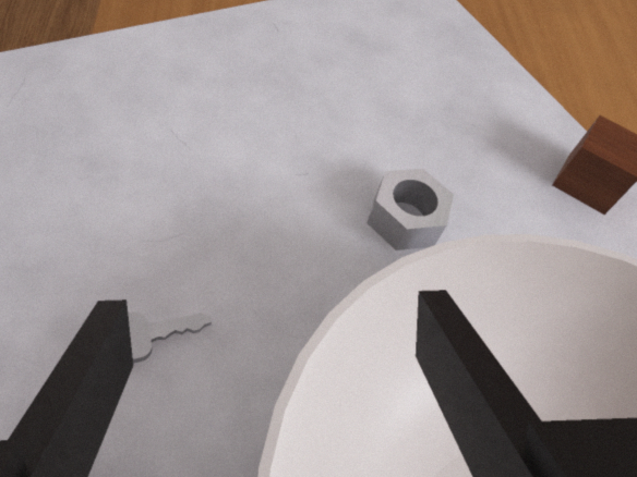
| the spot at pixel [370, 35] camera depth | 14.2 inches |
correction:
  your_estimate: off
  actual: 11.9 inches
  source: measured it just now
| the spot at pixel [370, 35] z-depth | 11.9 inches |
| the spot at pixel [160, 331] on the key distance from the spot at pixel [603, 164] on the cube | 7 inches |
